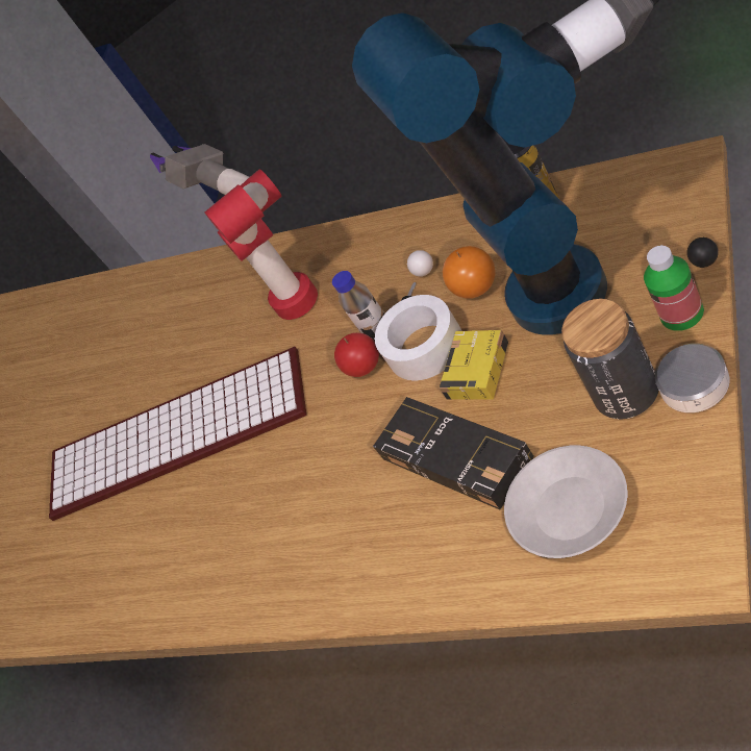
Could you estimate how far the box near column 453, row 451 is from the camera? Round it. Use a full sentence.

Seen from the camera, the box near column 453, row 451 lies at a depth of 153 centimetres.

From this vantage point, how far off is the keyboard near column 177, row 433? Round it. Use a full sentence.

The keyboard near column 177, row 433 has a depth from the camera of 180 centimetres.

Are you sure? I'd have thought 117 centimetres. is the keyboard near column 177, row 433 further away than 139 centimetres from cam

yes

